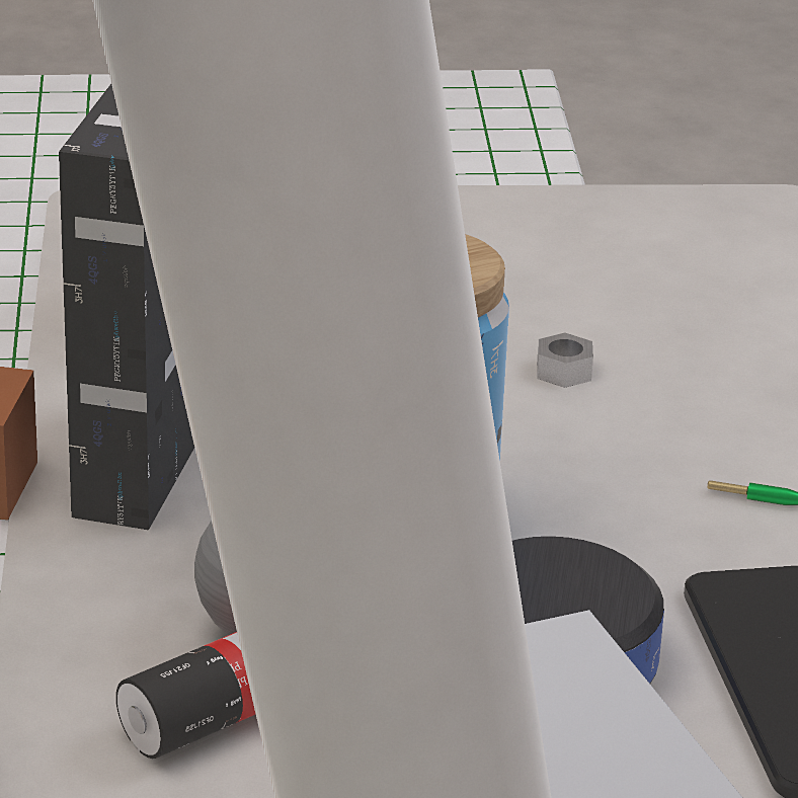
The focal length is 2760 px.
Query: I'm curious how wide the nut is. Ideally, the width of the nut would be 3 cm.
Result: 2.6 cm.
